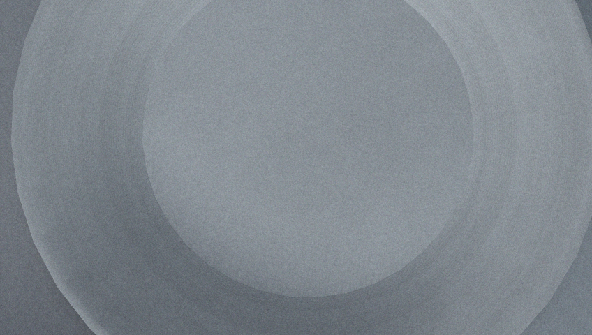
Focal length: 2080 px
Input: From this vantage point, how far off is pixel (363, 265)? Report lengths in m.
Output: approximately 0.752 m
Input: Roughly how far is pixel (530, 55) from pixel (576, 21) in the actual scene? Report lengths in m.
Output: approximately 0.021 m
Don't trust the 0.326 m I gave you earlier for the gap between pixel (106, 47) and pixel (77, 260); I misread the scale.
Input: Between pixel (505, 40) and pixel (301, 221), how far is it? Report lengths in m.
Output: approximately 0.099 m
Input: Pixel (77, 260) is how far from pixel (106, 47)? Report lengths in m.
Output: approximately 0.079 m
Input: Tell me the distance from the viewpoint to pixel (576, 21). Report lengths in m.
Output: approximately 0.744 m
